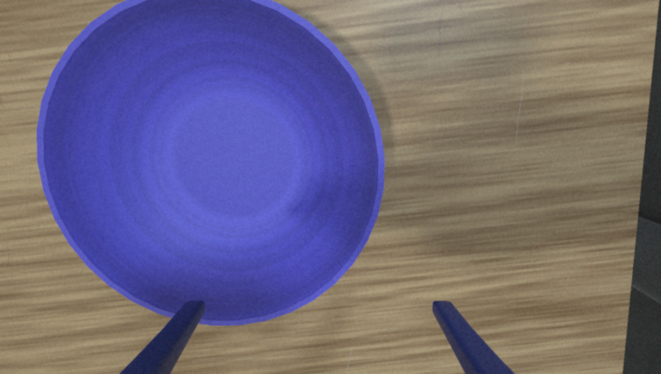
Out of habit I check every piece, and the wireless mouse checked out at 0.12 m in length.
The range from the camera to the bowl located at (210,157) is 0.21 m.
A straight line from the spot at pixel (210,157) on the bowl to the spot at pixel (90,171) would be 0.06 m long.
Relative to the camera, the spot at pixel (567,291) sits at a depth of 0.23 m.
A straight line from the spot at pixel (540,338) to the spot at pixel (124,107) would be 0.29 m long.
